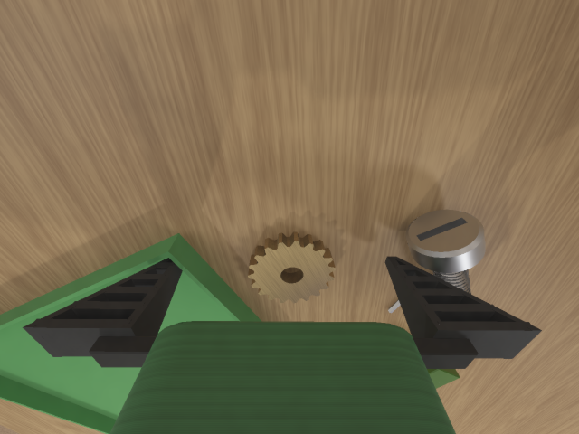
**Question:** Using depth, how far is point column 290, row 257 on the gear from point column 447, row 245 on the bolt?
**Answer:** approx. 0.071 m

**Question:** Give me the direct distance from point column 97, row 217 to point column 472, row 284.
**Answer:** approx. 0.22 m

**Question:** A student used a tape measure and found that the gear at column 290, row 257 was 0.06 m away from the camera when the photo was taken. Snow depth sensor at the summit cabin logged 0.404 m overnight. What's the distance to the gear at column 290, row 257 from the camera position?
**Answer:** 0.06 m

